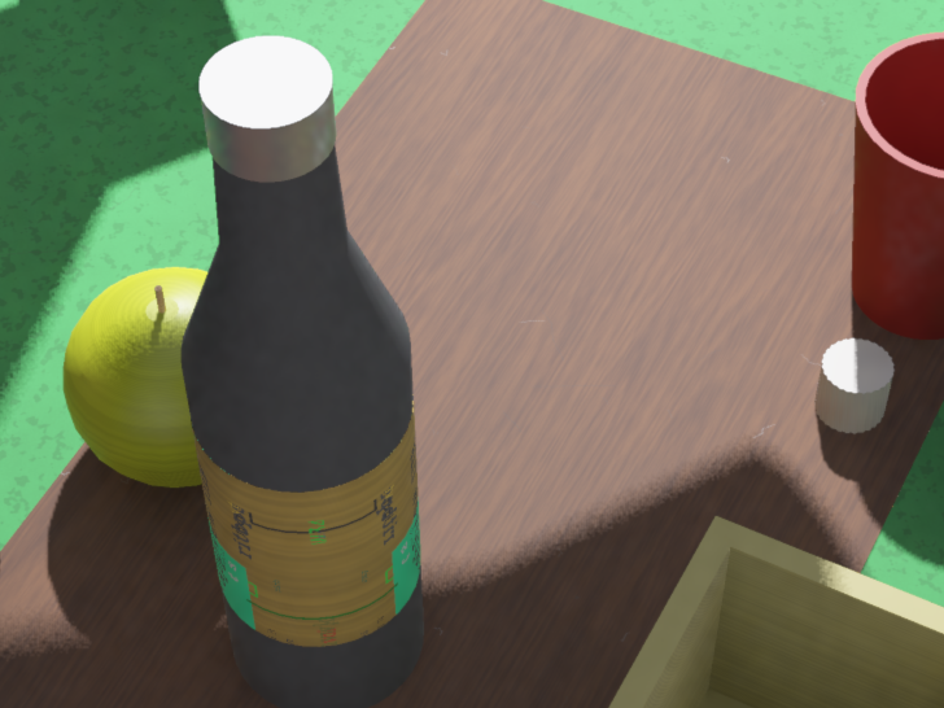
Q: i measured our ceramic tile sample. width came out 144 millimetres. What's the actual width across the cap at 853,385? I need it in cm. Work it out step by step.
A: Depth ≈ 69.7 cm
Endpoints: (819, 378), (888, 393)
Size in pixels = √((888 - 819)² + (393 - 378)²) = 71 px
Focal length ≈ 2150 px
Actual size = depth · size in pixels / focal length = 69.7 · 71 / 2150 = 2.3 cm
